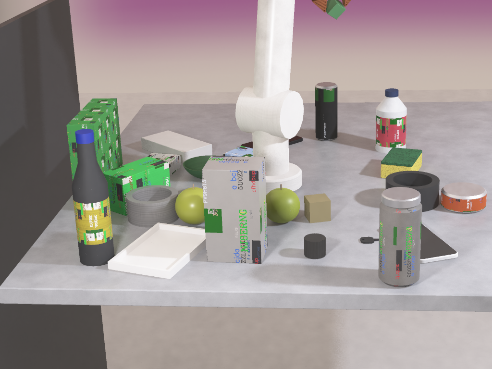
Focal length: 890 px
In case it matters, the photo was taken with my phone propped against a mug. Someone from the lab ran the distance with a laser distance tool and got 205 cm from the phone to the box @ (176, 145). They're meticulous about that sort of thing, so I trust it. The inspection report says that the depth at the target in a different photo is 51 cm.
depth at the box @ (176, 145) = 205 cm
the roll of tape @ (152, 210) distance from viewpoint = 166 cm
